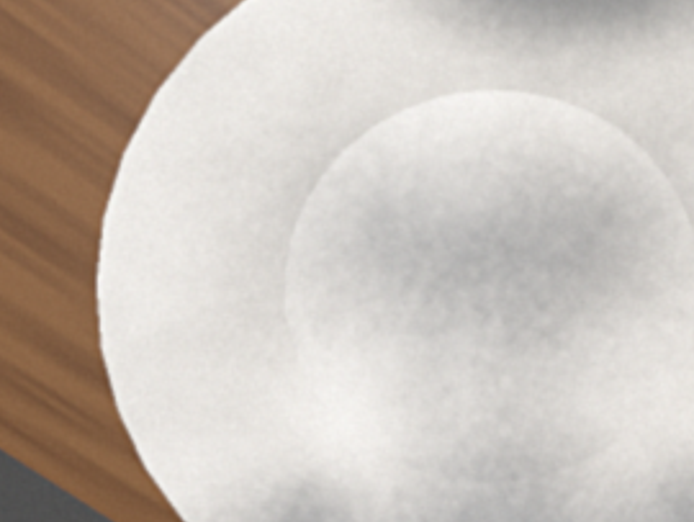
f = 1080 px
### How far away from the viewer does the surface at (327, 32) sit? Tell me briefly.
19.1 cm, roughly.

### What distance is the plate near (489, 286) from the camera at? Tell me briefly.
The depth is 21.3 cm.

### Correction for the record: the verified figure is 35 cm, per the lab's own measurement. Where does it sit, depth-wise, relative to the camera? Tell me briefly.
The stated value is 35 cm.

